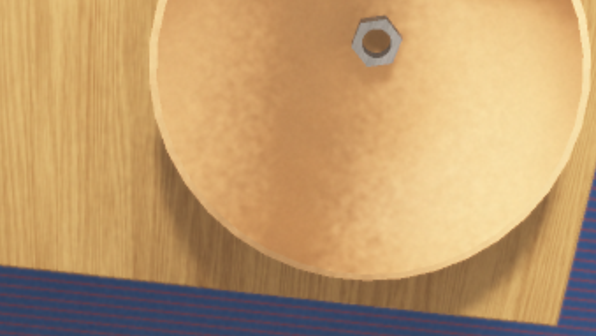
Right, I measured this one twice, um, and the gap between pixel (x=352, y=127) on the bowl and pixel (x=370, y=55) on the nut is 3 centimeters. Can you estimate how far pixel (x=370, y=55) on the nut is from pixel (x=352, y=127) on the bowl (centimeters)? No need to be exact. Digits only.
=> 3
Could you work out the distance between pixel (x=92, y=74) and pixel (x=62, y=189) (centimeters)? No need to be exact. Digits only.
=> 5
